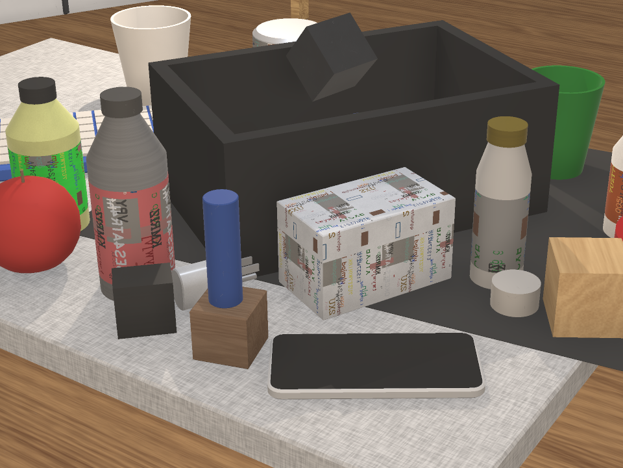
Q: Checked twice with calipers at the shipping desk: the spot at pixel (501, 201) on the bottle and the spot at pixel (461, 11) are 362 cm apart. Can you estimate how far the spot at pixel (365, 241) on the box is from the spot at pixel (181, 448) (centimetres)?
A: 121
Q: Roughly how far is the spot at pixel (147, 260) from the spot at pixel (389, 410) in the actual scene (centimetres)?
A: 26
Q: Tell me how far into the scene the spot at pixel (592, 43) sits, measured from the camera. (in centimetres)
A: 410
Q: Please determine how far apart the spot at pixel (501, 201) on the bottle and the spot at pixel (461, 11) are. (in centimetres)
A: 362
